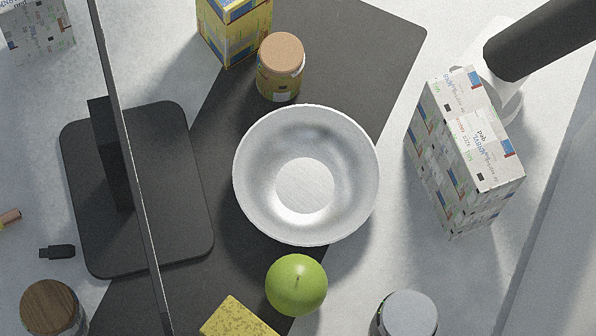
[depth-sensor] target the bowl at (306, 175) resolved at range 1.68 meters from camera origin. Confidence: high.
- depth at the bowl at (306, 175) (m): 1.68
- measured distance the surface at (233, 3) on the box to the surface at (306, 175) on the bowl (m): 0.26
